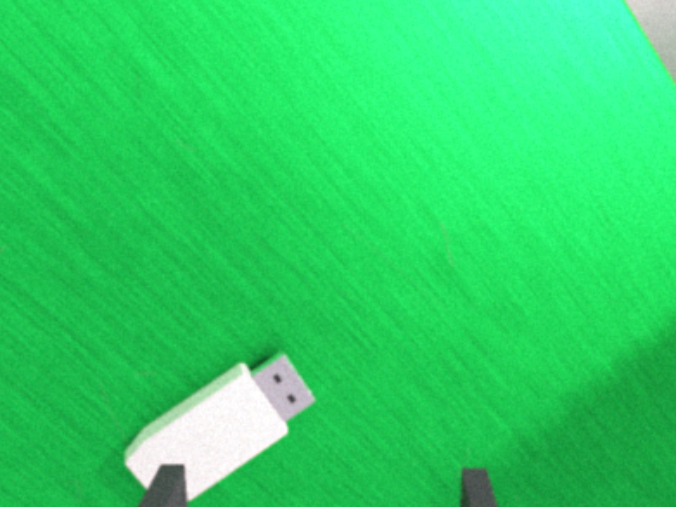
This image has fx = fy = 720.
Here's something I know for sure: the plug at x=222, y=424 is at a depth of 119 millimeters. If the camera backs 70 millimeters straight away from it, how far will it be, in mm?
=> 189
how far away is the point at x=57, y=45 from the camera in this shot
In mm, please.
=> 105
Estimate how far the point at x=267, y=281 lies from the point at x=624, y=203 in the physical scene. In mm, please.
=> 69
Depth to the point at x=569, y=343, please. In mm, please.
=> 139
